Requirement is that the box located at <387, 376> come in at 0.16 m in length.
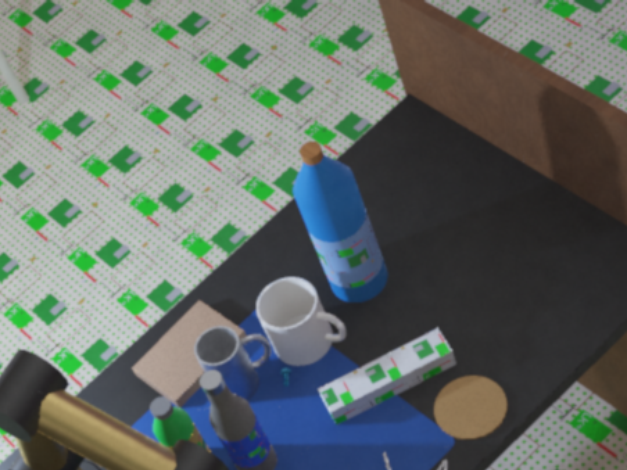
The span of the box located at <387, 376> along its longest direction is 0.19 m.
